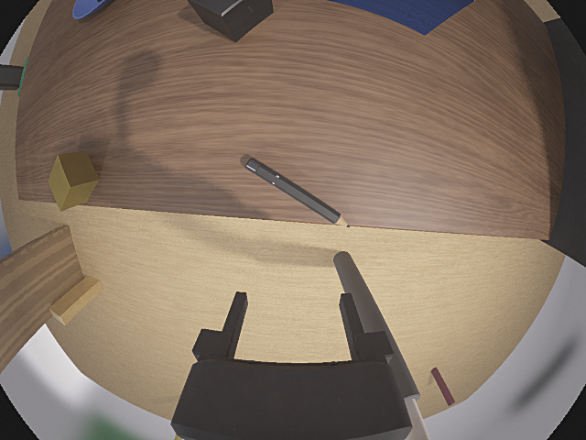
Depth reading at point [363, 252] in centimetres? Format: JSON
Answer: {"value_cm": 96.9}
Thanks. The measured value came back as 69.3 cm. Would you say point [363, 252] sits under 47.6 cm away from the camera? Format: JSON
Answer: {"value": false}
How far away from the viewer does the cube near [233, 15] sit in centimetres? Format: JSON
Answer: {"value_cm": 6.5}
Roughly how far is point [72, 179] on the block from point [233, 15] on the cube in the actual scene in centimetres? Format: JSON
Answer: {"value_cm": 14.8}
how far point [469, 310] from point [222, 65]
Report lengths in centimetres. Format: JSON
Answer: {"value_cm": 144.6}
